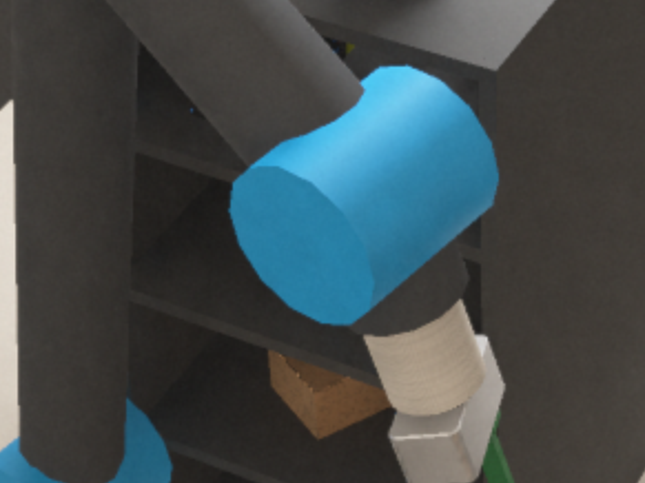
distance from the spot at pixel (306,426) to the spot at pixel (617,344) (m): 0.25
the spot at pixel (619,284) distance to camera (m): 1.82
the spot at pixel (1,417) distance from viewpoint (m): 2.14
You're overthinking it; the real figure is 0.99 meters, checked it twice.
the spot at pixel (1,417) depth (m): 0.99
